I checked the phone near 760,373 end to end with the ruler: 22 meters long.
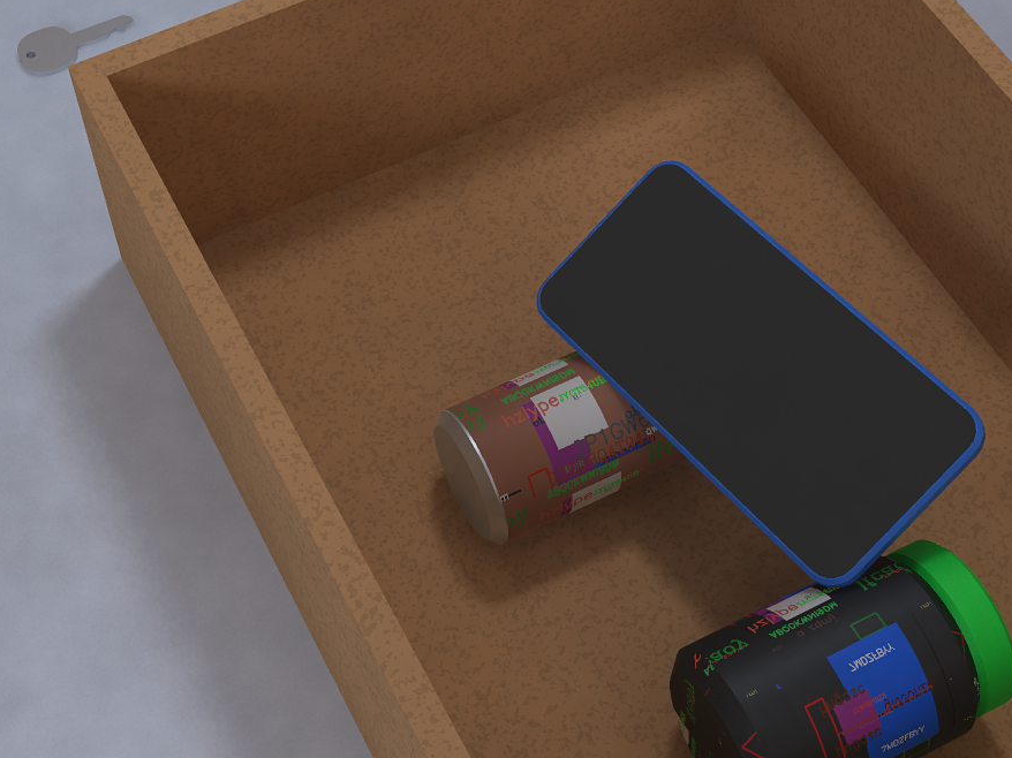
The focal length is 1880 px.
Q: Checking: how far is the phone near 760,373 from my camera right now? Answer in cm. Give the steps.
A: 22 meters can't be right, so I'll go by the picture.
True size ≈ 15.9 cm
Endpoints: (605, 216), (917, 517)
Size in pixels = √((917 − 605)² + (517 − 216)²) = 434 px
Depth = focal length × true size / size in pixels = 1880 × 15.9 / 434 = 68.9 cm
